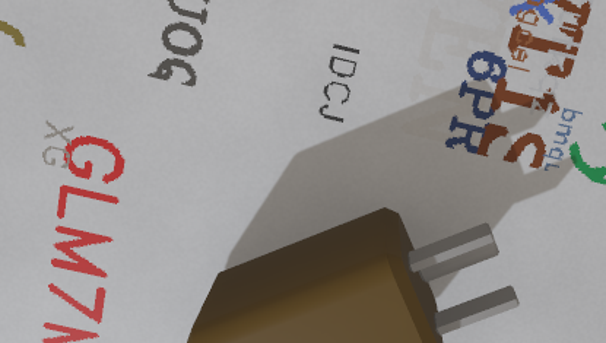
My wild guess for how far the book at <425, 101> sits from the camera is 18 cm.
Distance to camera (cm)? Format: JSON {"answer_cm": 15.8}
